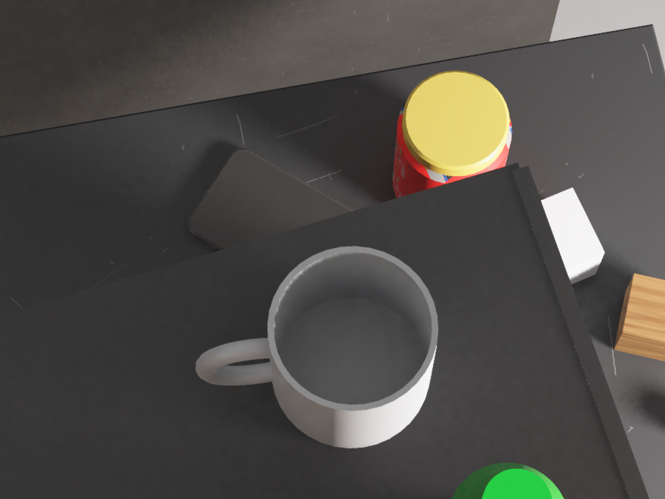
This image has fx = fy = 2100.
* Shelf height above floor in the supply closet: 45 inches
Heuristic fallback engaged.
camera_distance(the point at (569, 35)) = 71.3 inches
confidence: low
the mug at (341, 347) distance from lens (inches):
42.2
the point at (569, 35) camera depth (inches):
96.4
